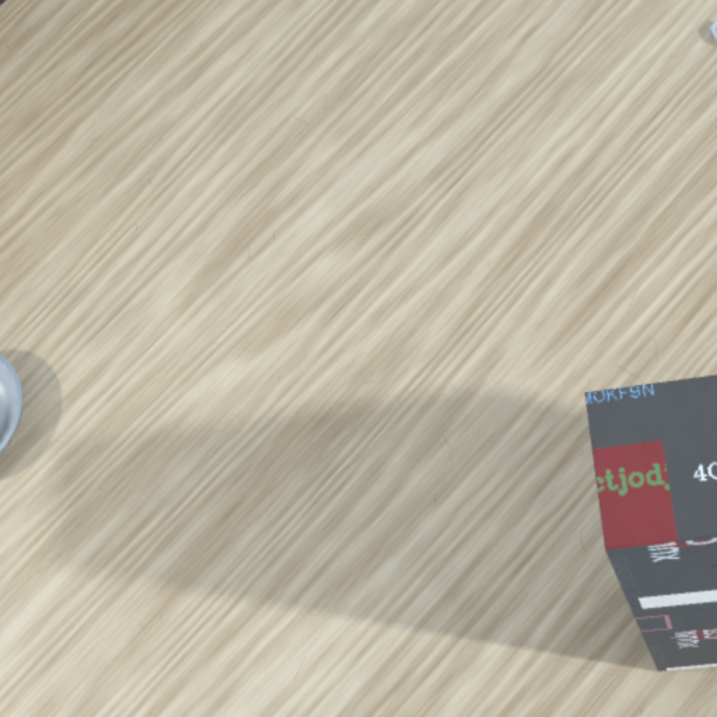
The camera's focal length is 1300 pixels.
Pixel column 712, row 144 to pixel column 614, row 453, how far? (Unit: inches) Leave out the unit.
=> 15.5
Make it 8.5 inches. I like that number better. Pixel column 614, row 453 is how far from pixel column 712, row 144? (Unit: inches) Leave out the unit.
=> 15.5
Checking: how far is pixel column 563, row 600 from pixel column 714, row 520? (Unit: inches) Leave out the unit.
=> 11.5
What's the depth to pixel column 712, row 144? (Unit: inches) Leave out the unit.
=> 30.5
